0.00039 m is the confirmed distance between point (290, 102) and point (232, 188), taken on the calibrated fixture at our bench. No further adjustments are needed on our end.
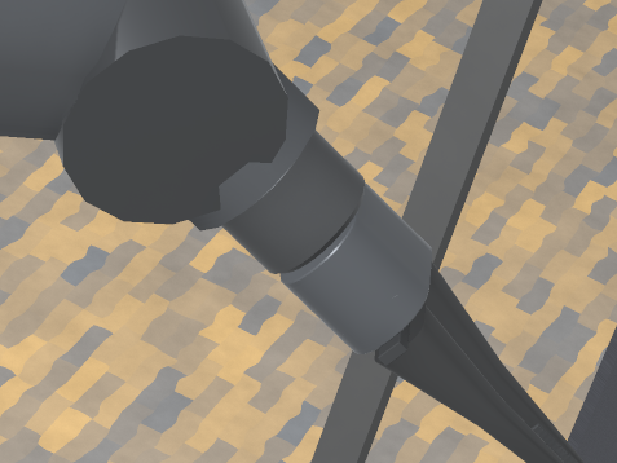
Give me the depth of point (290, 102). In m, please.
About 1.41 m.
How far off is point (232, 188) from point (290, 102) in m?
I think there's been a mix-up: it looks like 0.05 m, not 0.00039 m.
